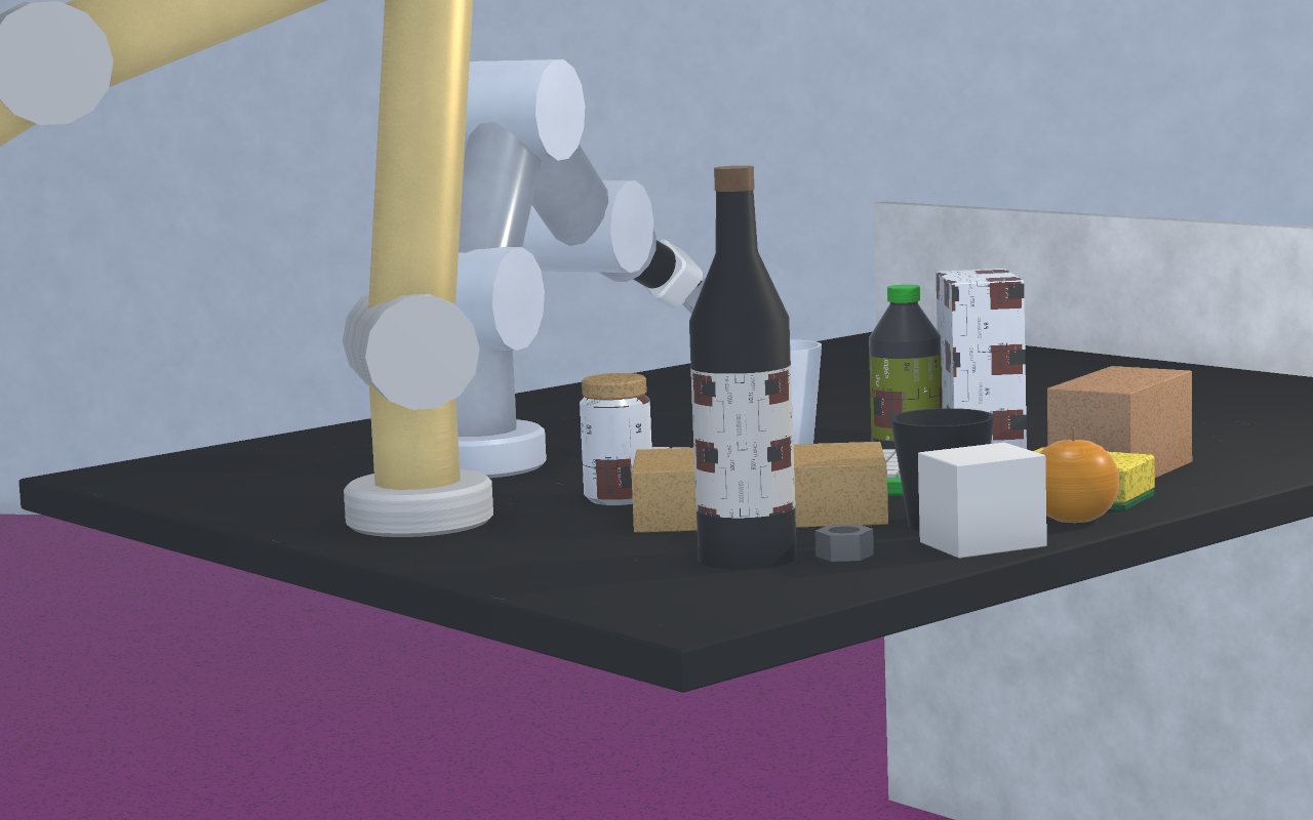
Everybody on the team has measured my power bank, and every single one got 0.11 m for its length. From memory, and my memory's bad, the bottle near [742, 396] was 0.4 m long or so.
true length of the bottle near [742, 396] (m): 0.3
